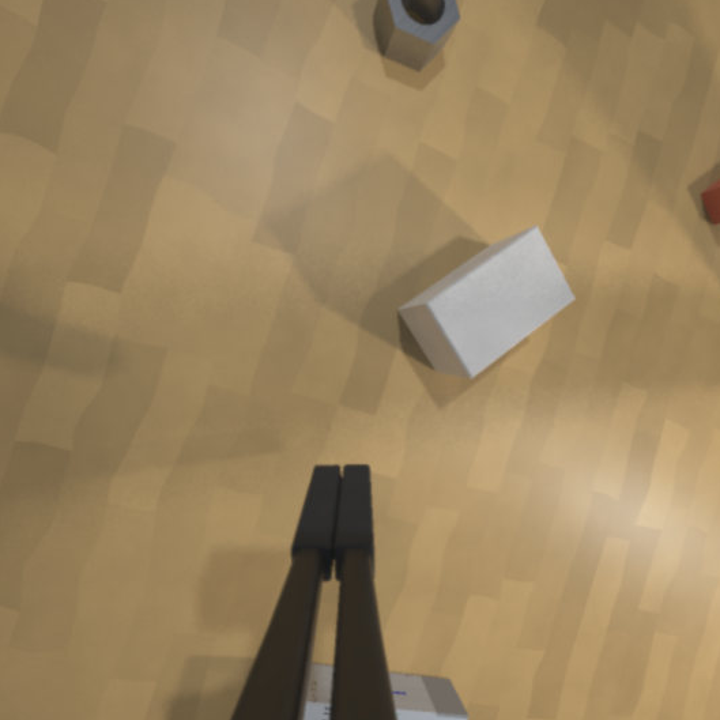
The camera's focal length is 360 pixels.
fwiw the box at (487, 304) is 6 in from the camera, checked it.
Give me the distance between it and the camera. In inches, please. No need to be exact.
6 in
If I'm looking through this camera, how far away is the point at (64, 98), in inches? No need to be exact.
around 6 in
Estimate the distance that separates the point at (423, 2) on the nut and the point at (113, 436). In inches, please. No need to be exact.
around 10 in
